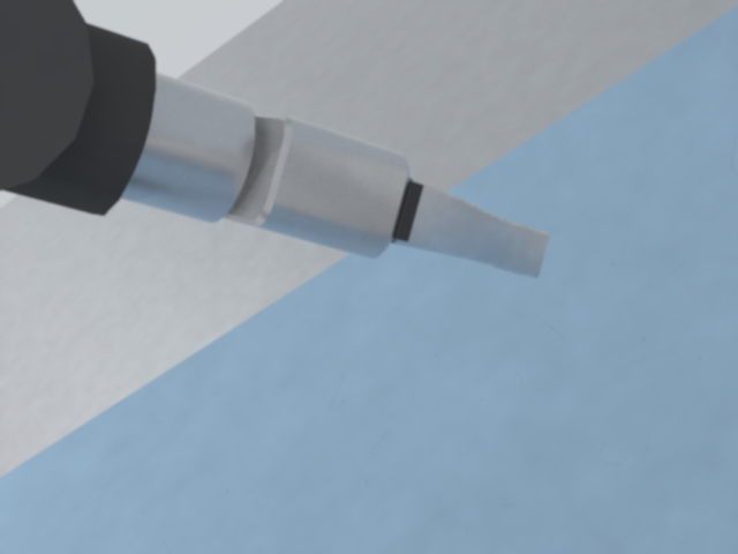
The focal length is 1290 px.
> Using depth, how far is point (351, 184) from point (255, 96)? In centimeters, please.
Approx. 356.5 cm.
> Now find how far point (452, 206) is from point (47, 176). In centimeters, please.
Approx. 15.7 cm.
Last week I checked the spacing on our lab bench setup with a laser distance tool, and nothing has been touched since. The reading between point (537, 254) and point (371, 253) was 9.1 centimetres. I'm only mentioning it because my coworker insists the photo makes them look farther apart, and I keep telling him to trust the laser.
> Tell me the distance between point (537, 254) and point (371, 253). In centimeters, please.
9.1 cm.
